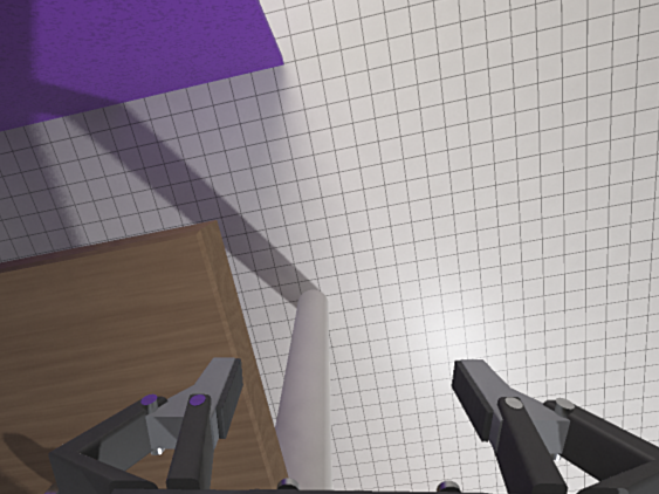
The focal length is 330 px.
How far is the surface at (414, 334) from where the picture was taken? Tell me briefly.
The surface at (414, 334) has a depth from the camera of 100.5 cm.

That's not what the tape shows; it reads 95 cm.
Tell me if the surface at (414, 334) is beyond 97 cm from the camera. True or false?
false

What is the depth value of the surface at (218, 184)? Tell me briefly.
The surface at (218, 184) sits 82.8 cm from the camera.

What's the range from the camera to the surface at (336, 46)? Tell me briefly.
The camera is separated from the surface at (336, 46) by 75 cm.

